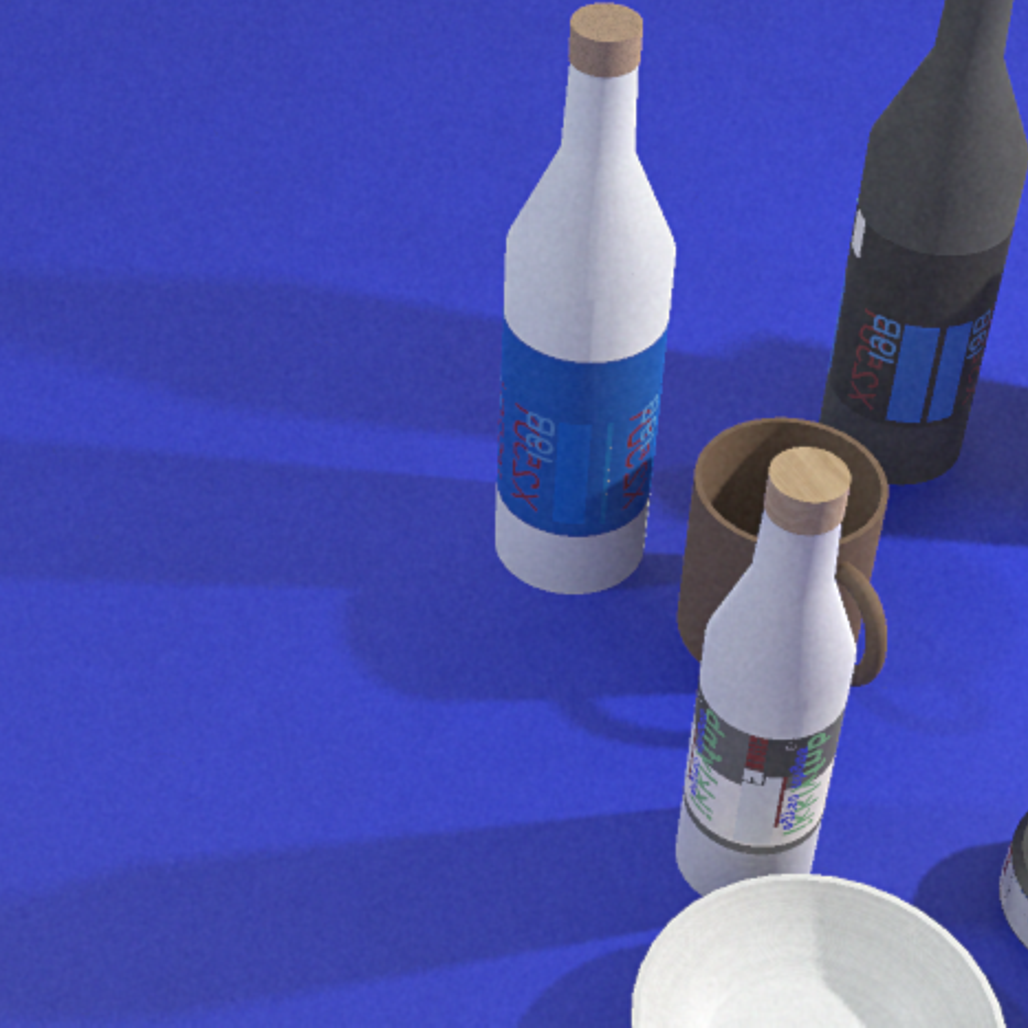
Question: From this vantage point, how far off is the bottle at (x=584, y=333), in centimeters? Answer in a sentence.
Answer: Seen from the camera, the bottle at (x=584, y=333) lies at a depth of 96.3 cm.

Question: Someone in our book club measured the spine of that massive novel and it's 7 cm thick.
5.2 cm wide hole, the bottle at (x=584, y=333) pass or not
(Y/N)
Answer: N

